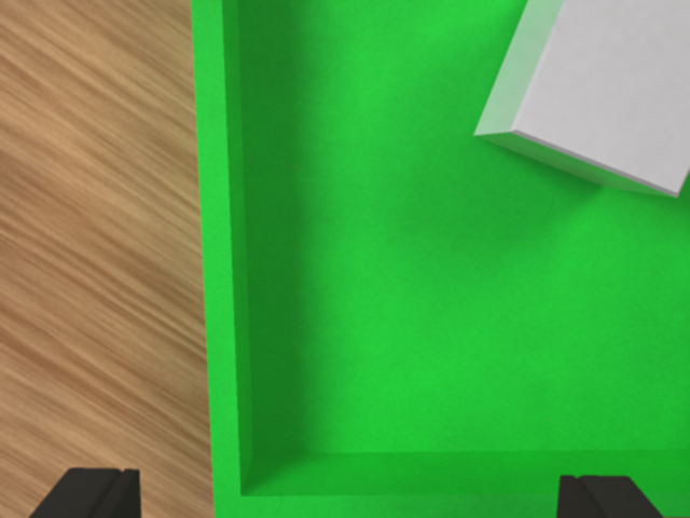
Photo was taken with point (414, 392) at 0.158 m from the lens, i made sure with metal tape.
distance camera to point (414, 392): 0.158 m
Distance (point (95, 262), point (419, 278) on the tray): 0.078 m
